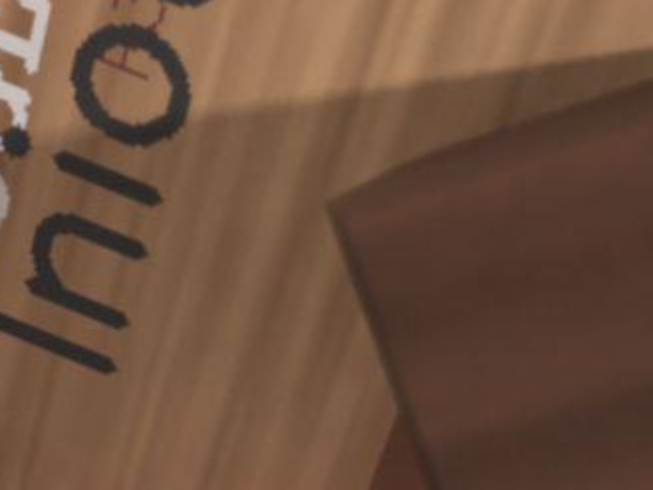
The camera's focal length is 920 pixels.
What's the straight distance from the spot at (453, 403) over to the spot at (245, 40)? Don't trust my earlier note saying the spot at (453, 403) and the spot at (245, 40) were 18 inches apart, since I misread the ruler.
2.4 inches

